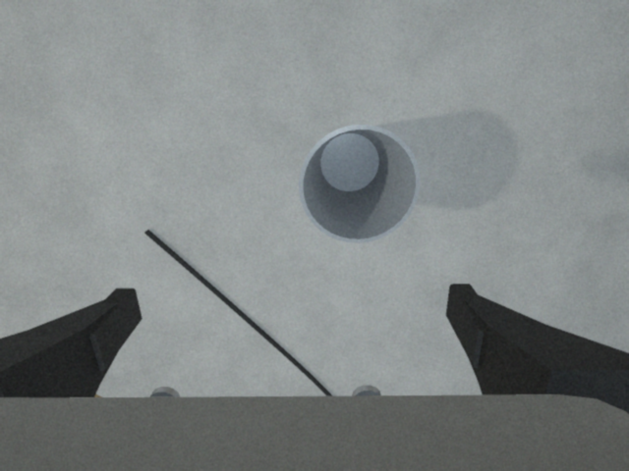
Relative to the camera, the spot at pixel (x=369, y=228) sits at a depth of 11.2 inches.
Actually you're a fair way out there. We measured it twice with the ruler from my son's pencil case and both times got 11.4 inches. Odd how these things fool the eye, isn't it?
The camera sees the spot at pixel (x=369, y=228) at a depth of 11.4 inches.
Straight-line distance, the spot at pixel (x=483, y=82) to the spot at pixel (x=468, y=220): 4.8 inches.
